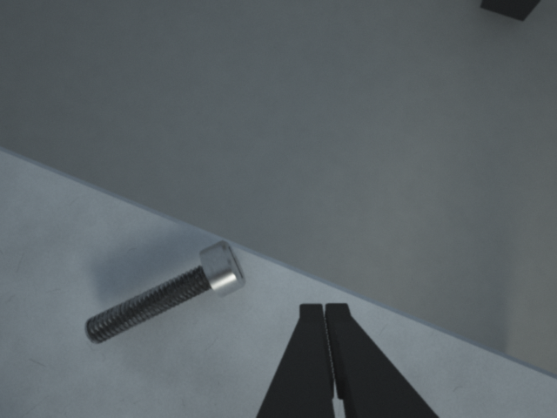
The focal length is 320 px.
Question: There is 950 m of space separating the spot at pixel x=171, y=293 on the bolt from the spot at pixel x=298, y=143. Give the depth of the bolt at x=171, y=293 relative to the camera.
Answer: 136 millimeters

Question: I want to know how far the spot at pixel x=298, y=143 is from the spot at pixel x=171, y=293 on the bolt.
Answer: It looks closer to 946 millimeters, so I'd double-check that 950 m.

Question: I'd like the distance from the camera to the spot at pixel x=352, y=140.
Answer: 1030 millimeters

